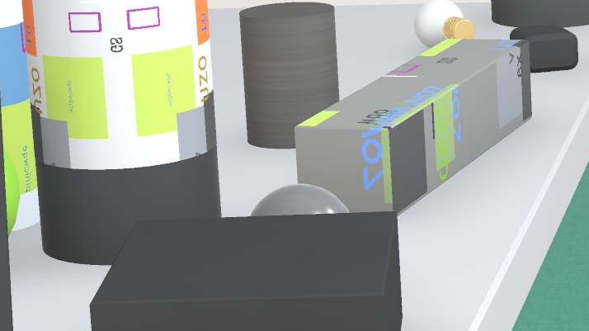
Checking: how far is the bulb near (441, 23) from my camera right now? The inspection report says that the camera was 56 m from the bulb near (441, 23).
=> It looks closer to 55.7 inches, so I'd double-check that 56 m.
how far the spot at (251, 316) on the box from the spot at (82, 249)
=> About 8.7 inches
